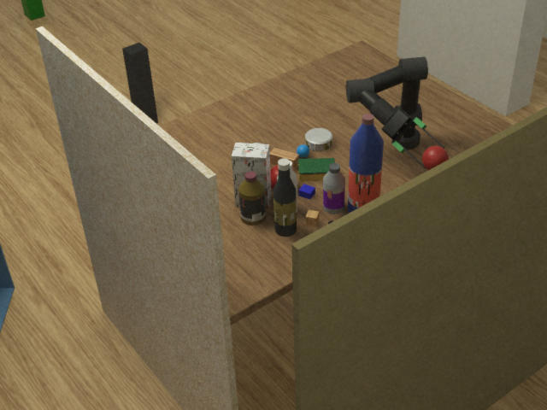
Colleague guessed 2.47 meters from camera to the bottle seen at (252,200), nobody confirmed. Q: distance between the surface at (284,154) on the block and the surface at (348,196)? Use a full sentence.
A straight line from the surface at (284,154) on the block to the surface at (348,196) would be 0.28 meters long.

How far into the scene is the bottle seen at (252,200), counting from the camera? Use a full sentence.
The distance between the lens and the bottle seen at (252,200) is 2.22 meters.

